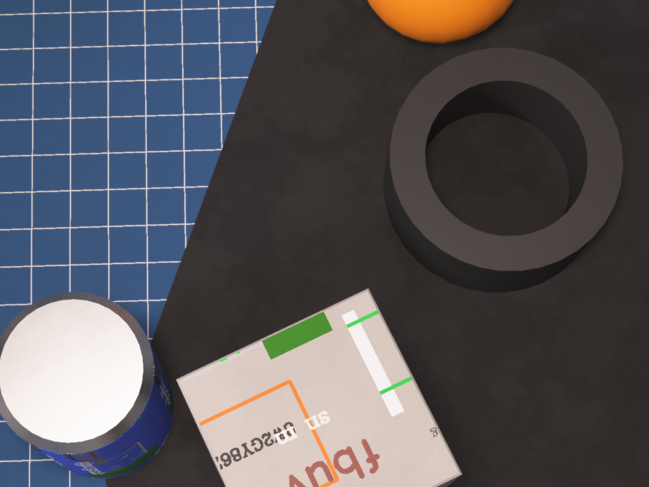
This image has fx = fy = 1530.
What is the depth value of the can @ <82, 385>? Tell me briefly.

Estimated at 0.613 m.

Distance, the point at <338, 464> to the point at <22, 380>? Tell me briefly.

Straight line: 0.157 m.

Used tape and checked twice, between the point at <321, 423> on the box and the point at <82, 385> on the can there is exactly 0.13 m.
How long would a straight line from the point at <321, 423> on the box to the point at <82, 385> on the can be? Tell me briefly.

From what you told me, 0.13 m.

